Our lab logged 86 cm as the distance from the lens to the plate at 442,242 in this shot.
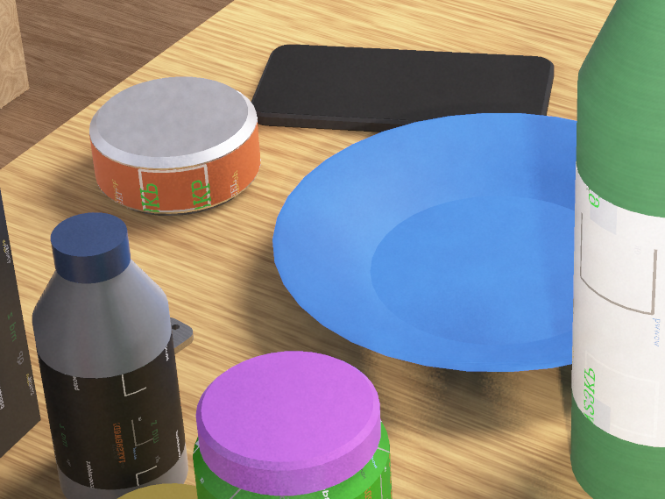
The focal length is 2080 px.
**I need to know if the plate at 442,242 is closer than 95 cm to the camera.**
Yes

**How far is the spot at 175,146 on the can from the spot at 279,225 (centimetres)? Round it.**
Approximately 7 cm

